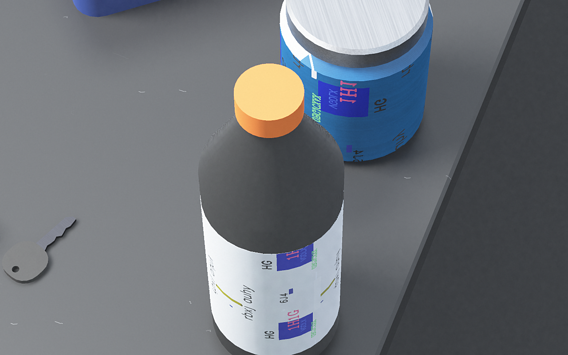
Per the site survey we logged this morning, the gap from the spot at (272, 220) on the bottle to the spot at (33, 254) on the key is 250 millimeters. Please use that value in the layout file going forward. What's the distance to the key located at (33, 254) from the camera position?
The depth is 1090 millimeters.
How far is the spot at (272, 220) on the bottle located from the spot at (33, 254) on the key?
According to the information above, 250 millimeters.
